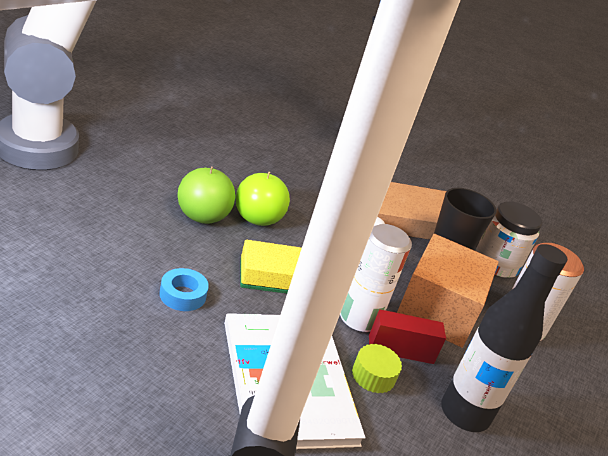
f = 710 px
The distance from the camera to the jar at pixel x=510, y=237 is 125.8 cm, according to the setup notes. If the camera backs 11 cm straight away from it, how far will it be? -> 136.8 cm
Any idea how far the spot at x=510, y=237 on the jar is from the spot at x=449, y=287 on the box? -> about 23.3 cm
